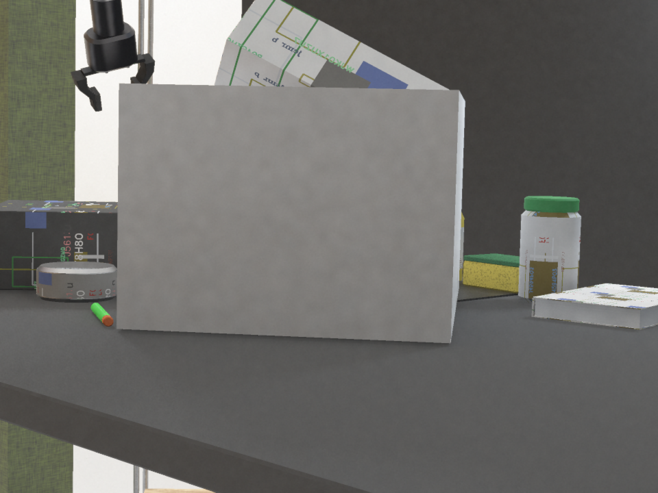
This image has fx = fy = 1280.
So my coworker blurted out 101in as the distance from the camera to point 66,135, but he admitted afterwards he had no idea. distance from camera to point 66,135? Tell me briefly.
Around 108.7in.

